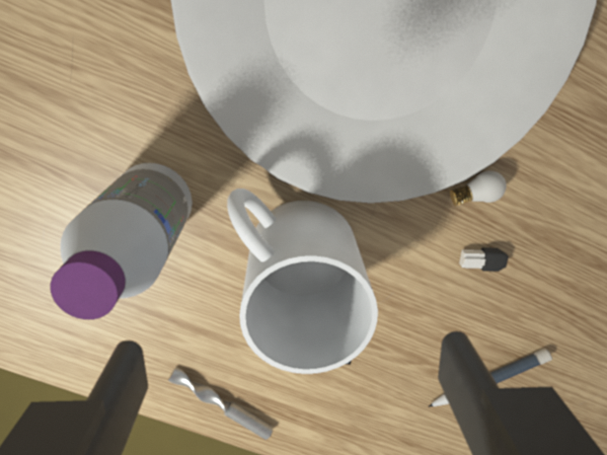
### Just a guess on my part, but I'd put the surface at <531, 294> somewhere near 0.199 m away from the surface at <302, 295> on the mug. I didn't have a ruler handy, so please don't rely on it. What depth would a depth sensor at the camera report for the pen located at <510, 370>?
0.394 m

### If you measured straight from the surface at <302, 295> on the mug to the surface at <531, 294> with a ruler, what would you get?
0.179 m

